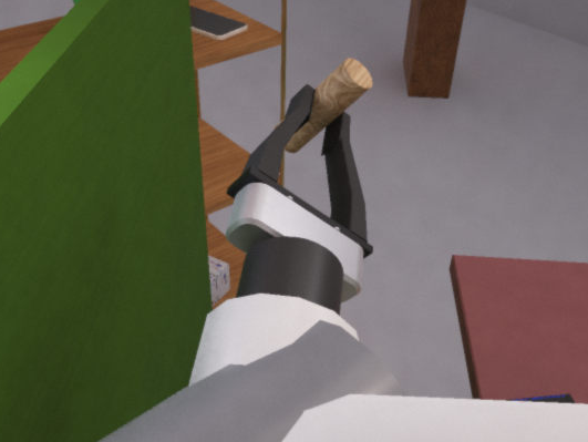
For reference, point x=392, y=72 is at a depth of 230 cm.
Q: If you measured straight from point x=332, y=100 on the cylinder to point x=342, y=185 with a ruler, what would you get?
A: about 4.3 cm
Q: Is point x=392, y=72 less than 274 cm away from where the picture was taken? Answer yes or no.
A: yes
